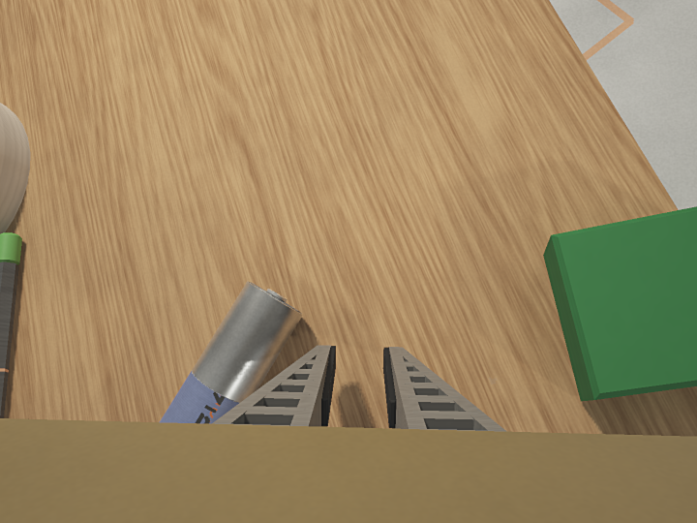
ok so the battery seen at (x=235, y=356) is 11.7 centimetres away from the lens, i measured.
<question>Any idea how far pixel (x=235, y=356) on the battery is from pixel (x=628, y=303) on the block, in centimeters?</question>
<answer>8.1 centimetres</answer>
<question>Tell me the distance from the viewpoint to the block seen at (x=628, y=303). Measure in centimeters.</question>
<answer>9.9 centimetres</answer>
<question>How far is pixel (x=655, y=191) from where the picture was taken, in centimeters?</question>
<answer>11.9 centimetres</answer>
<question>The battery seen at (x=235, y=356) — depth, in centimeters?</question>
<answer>11.7 centimetres</answer>
